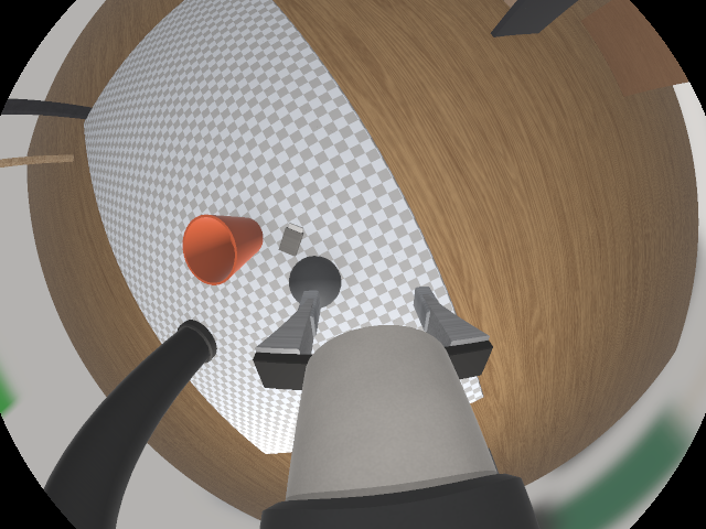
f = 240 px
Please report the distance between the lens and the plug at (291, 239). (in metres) 0.31 m.
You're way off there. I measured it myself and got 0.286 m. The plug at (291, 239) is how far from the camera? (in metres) 0.286 m.
